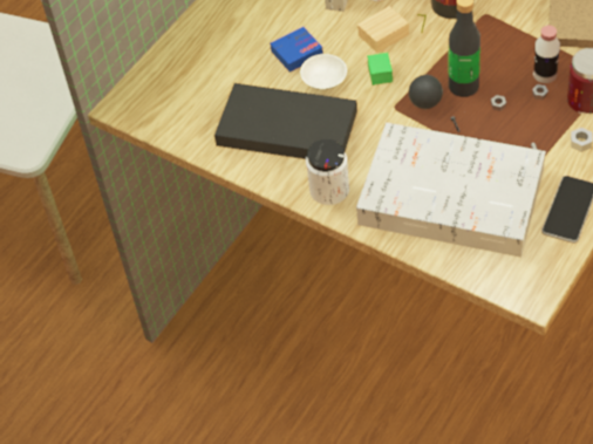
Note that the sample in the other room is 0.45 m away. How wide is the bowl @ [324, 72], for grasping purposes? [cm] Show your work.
Depth ≈ 276.8 cm
Edge pixels: (301, 72), (346, 72)
Size in pixels = 346 - 301 = 45 px
Focal length ≈ 1410 px
Physical size = depth * size in pixels / focal length = 276.8 * 45 / 1410 = 8.8 cm
